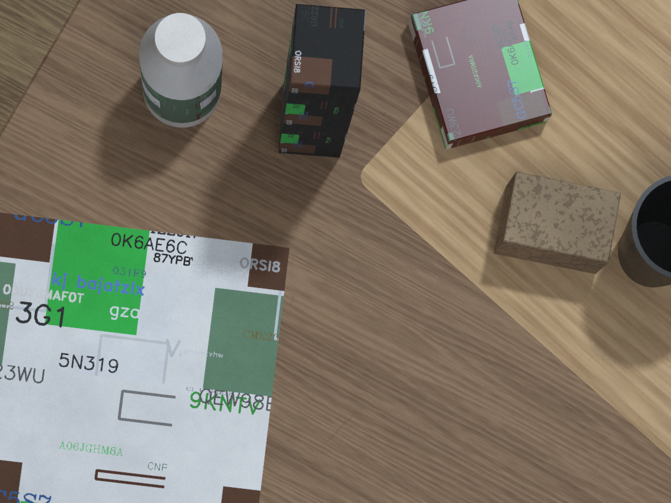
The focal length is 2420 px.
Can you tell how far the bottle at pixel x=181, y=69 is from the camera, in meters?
1.45 m
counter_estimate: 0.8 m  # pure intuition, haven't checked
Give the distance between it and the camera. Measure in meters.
1.45 m
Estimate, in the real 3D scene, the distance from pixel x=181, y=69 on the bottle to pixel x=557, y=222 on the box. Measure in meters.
0.26 m
